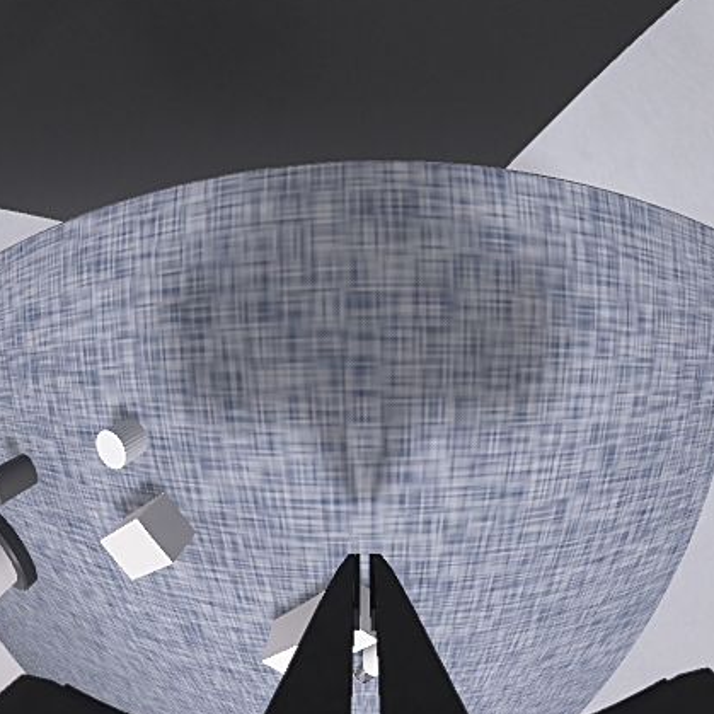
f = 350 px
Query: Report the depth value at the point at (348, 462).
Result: 6.2 in
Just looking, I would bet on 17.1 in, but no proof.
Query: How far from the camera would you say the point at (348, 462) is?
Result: 6.2 in
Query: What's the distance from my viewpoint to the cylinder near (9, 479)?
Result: 5.6 in
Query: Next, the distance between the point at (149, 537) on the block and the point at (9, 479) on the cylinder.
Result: 5.4 in
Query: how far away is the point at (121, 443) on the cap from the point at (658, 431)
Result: 11.7 in
